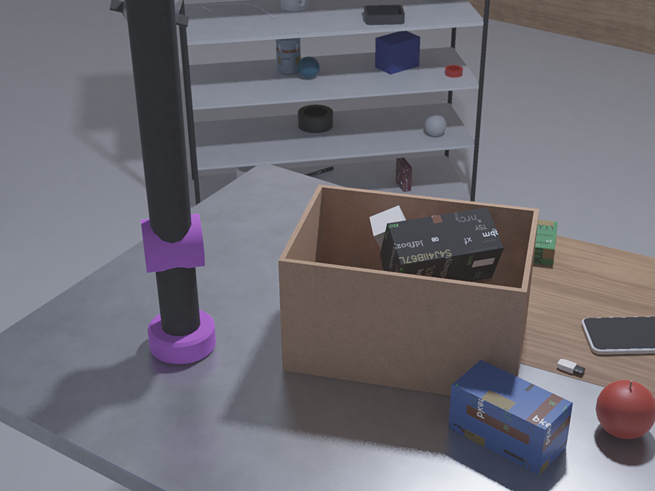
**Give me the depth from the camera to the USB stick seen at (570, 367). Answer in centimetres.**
135.7 cm

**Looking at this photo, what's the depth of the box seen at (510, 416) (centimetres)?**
119.5 cm

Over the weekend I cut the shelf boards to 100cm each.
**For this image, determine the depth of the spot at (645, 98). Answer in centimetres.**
400.3 cm

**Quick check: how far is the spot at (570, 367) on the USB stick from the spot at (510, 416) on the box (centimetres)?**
19.8 cm

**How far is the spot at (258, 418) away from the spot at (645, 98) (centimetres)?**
310.3 cm

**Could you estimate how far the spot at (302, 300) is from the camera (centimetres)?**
130.4 cm

